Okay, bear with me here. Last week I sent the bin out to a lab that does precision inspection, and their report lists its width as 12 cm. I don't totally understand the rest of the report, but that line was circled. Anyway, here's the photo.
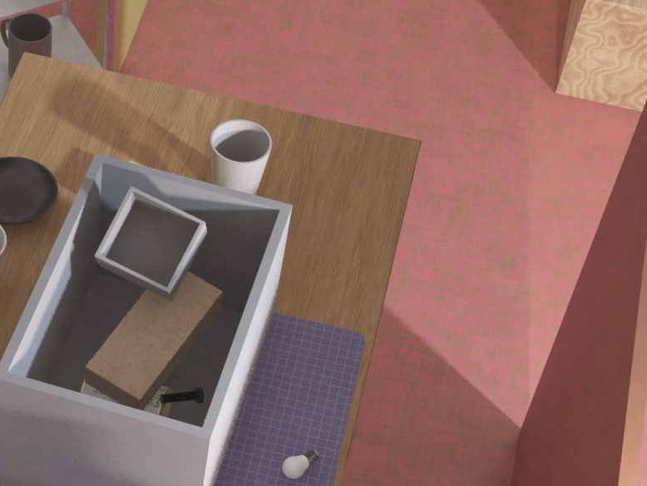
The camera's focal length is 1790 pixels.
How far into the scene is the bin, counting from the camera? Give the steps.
True span = 12.0 cm (from the question)
Edge pixels: (111, 223), (191, 263)
Span in the image = √((191 - 111)² + (263 - 223)²) = 89 px
Distance = focal length · true span / span in the image = 1790 · 12.0 / 89 = 241.3 cm
